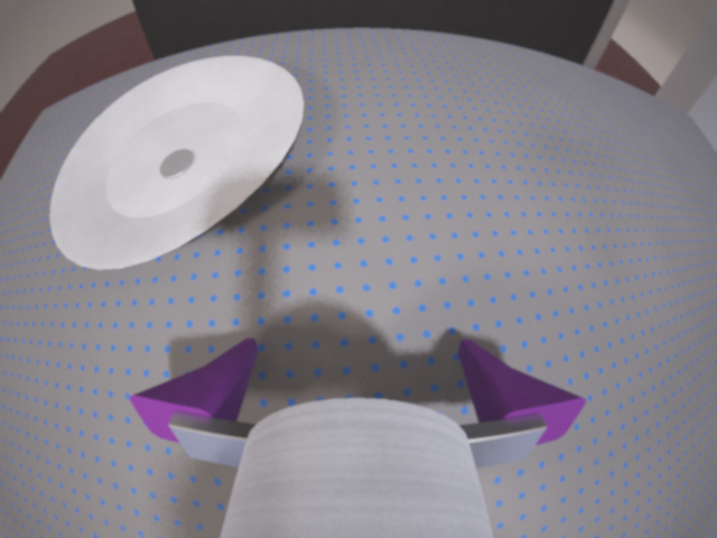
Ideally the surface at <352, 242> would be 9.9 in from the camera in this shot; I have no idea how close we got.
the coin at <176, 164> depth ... 5.9 in
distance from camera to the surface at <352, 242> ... 5.4 in
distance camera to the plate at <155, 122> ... 6.7 in
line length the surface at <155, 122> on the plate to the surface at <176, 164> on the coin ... 2.4 in
